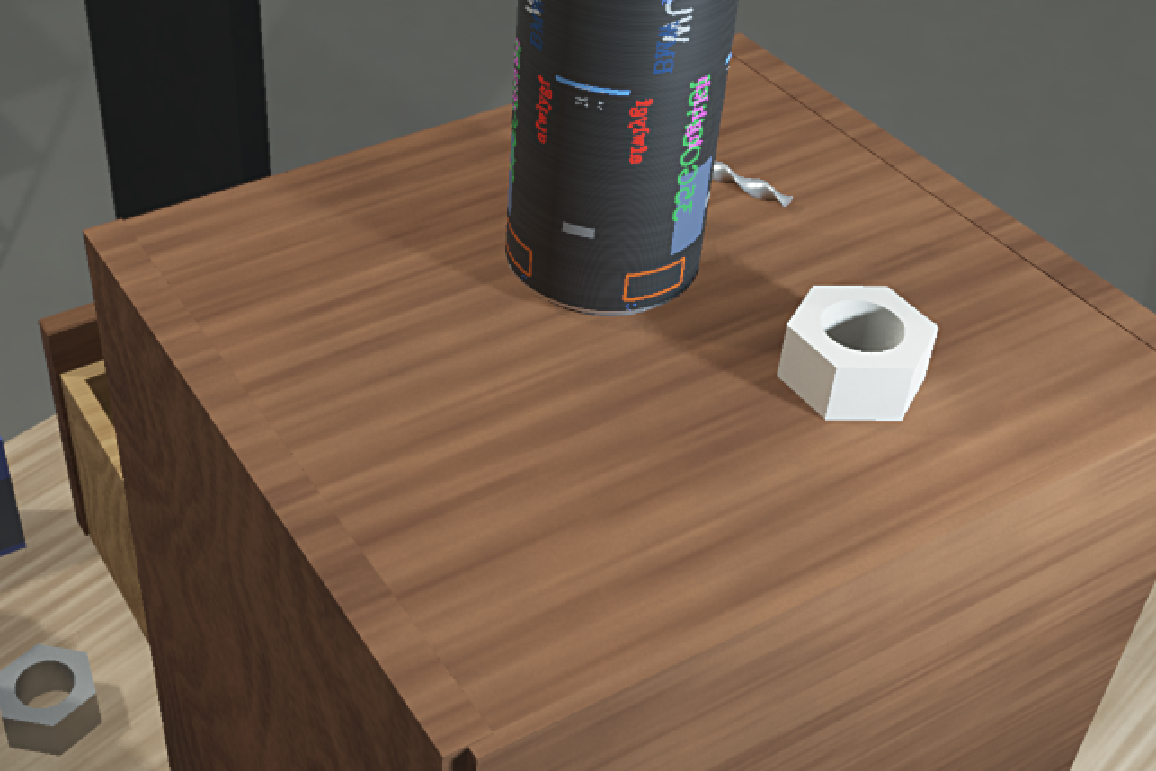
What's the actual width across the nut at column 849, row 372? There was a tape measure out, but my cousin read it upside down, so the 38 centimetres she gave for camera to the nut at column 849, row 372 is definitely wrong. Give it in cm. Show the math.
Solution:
Depth ≈ 38.1 cm
Opposite edges: (785, 332), (924, 371)
Size in the image = √((924 − 785)² + (371 − 332)²) = 144 px
Focal length ≈ 1580 px
Real size = depth × size in the image ÷ focal length = 38.1 × 144 ÷ 1580 = 3.5 cm
